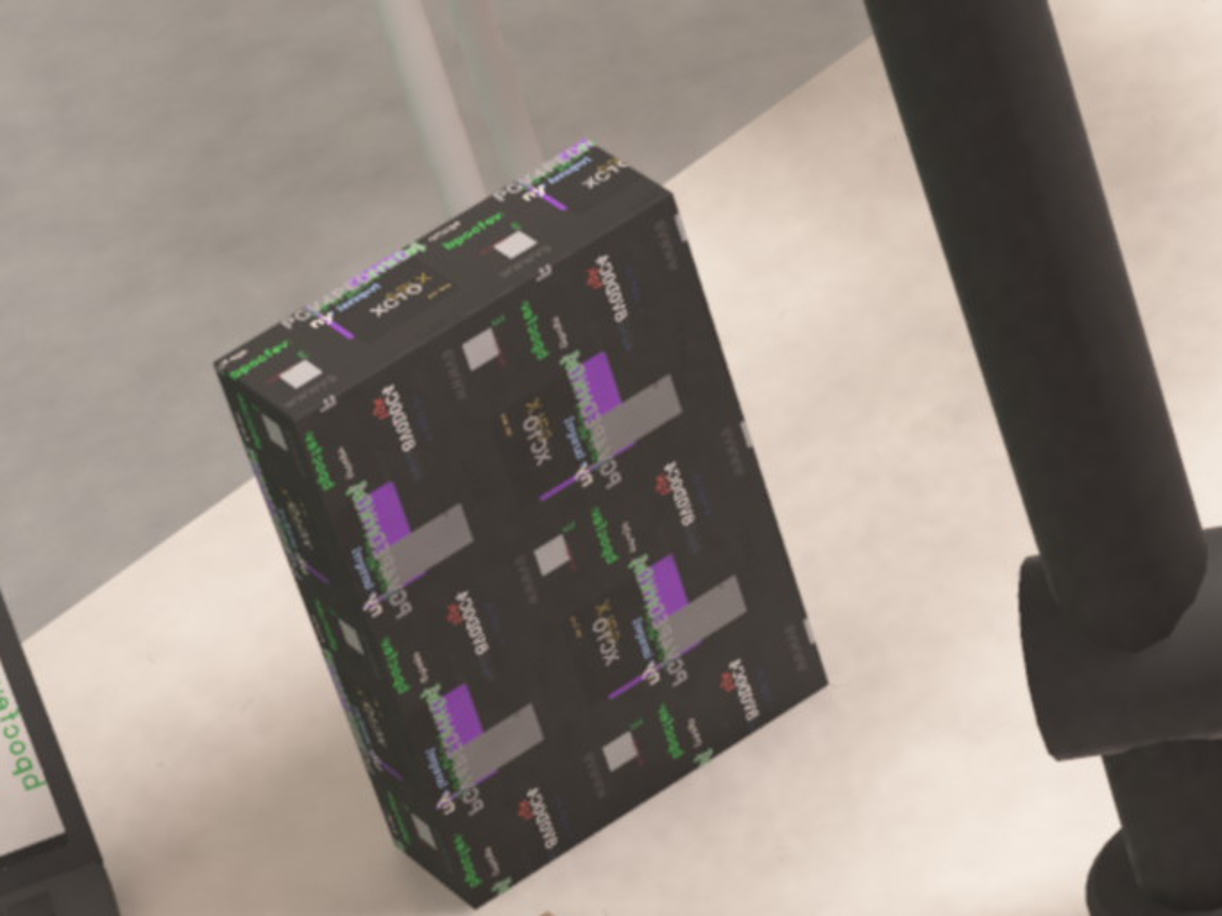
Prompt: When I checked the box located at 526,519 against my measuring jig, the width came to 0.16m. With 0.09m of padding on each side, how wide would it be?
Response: 0.34m

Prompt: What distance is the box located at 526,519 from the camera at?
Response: 2.11m

